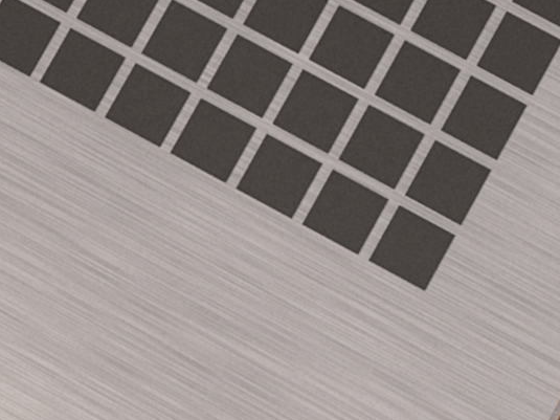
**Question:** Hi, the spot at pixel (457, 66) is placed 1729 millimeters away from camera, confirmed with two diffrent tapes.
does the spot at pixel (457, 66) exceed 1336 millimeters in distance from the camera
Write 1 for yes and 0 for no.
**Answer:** 1

